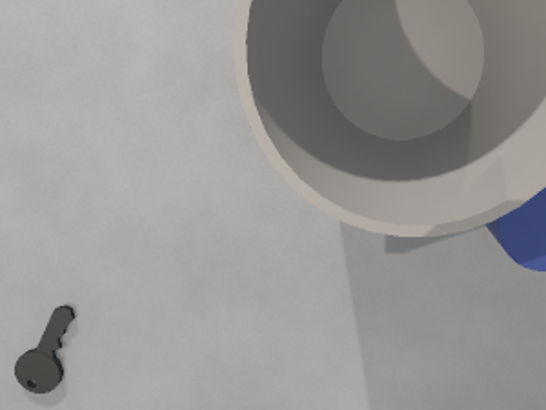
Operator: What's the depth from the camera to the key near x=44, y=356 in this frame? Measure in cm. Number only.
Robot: 26.3
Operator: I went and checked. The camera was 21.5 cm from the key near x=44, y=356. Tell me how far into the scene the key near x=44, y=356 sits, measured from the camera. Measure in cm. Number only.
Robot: 21.5
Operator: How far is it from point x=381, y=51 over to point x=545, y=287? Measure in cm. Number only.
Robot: 8.7
